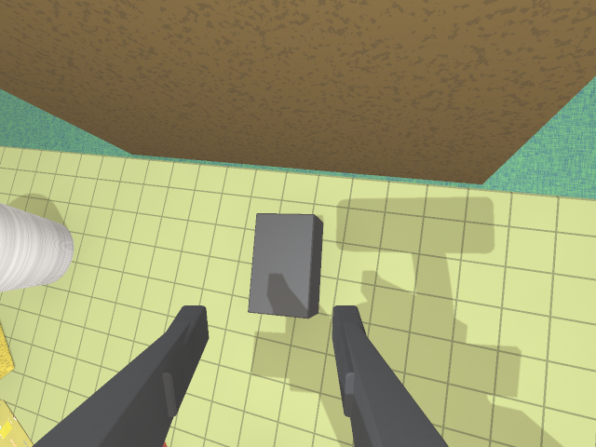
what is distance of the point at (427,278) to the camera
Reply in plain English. Relative to the camera, the point at (427,278) sits at a depth of 22.2 cm.
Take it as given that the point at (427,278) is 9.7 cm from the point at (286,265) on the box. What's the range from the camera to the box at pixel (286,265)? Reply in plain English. The depth at the box at pixel (286,265) is 21.1 cm.
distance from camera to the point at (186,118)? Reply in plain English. Measured from the camera, the point at (186,118) is 79 cm away.
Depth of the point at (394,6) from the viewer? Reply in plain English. The point at (394,6) is at a depth of 36.6 cm.
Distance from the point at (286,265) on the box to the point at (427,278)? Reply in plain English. The segment joining the point at (286,265) on the box and the point at (427,278) has a length of 9.7 cm.
